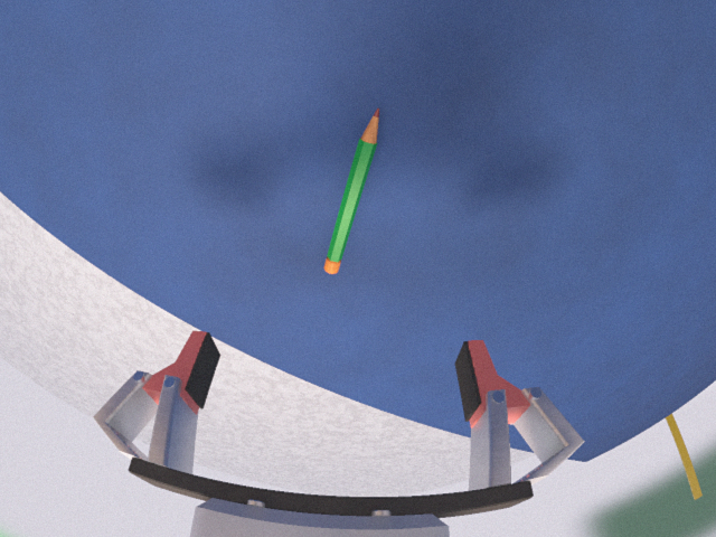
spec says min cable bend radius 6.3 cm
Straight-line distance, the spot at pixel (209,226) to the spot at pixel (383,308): 12.9 cm.
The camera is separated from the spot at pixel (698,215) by 16.6 cm.
